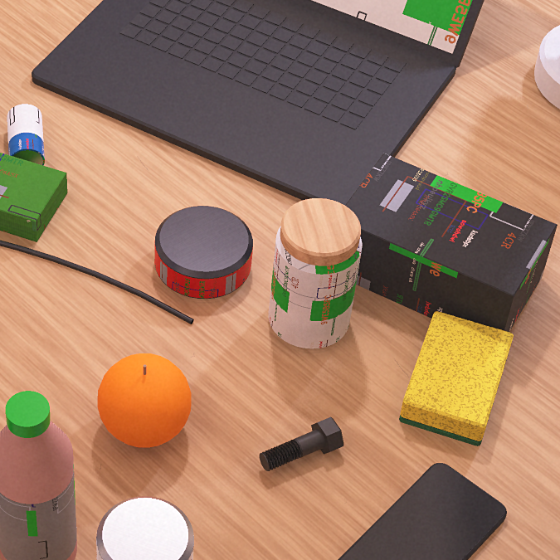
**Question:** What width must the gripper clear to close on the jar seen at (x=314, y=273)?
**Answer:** 0.07 meters

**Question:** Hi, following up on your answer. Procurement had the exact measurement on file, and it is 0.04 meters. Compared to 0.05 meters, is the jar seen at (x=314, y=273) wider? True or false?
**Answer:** false

